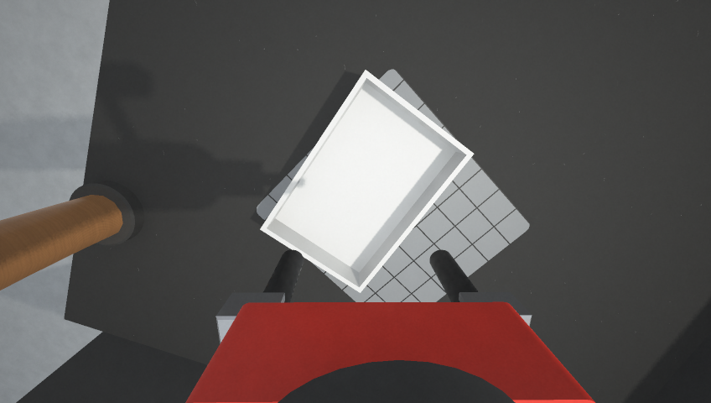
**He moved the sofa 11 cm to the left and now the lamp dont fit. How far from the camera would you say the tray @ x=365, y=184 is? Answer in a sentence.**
That's 39 cm.

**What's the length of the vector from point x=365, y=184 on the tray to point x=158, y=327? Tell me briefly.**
About 40.8 cm, straight-line.

